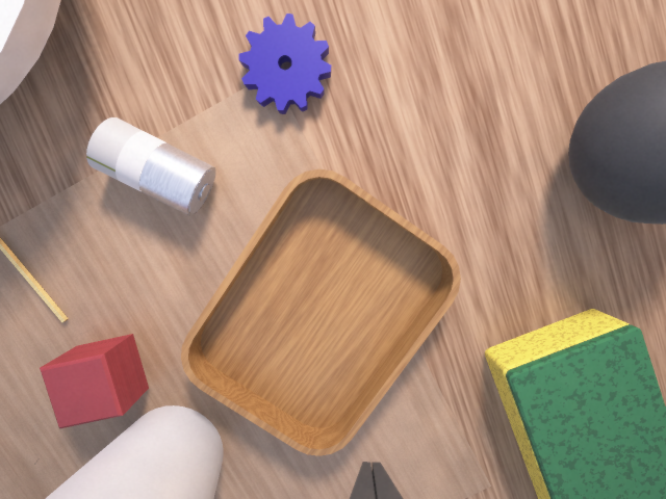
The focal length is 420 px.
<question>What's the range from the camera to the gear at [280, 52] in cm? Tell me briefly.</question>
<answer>19.2 cm or so.</answer>
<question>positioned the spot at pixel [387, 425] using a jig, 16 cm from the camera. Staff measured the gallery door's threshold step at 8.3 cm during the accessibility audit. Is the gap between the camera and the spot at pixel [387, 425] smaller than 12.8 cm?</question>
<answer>no</answer>
